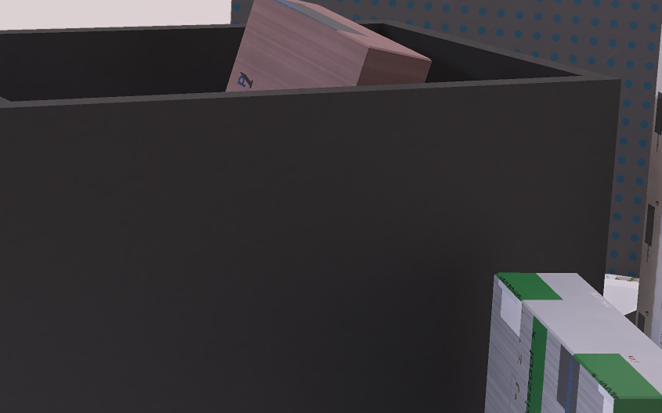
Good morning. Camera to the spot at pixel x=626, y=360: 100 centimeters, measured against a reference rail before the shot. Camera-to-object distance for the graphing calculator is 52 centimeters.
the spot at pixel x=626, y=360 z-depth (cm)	100
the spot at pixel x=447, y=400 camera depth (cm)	120.8
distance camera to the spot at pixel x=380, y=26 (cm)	142.4
